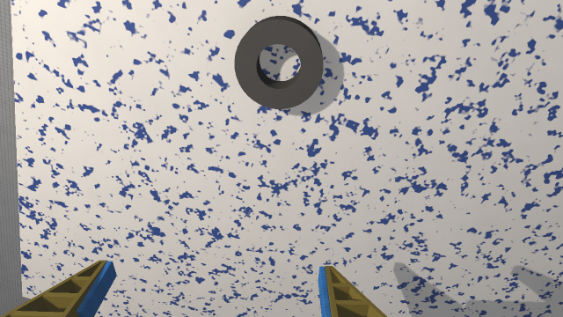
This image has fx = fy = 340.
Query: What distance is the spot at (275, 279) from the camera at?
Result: 38 cm.
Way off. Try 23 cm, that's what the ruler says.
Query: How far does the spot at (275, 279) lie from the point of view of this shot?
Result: 23 cm.
